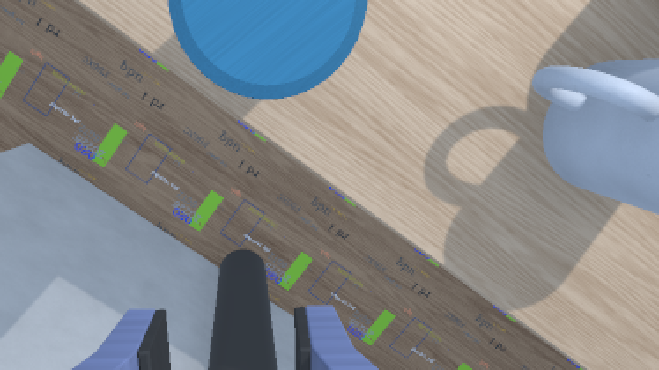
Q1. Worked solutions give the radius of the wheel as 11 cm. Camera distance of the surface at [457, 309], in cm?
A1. 105.2

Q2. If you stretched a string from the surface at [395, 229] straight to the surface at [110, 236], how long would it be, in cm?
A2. 59.1

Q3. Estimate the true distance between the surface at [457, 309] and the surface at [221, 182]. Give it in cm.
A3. 54.2

